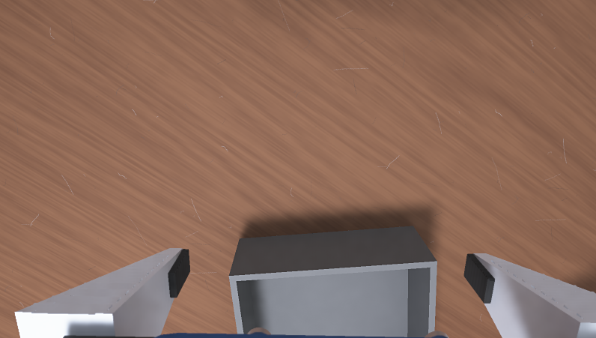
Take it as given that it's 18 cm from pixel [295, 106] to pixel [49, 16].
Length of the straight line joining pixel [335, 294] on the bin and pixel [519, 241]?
15.8 cm
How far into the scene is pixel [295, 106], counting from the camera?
28 cm
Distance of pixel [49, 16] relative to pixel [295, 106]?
18 cm
